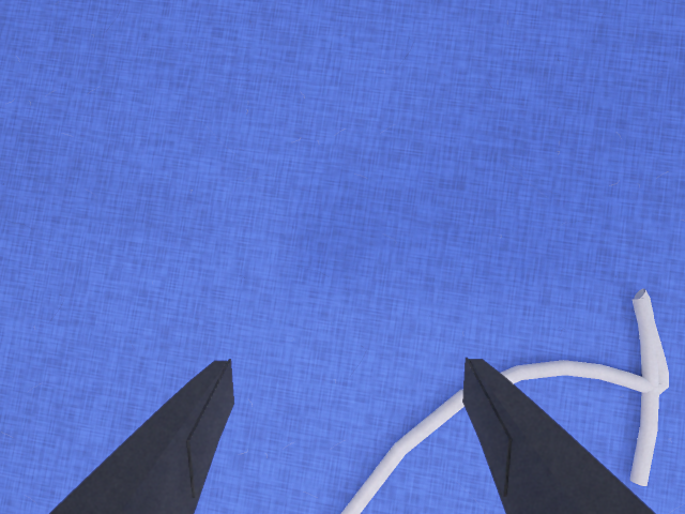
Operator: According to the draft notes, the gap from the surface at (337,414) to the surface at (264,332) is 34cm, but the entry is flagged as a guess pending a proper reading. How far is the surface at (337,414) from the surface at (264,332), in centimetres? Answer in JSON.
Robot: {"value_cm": 5.2}
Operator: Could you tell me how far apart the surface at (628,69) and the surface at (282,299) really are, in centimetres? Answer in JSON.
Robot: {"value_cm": 19.9}
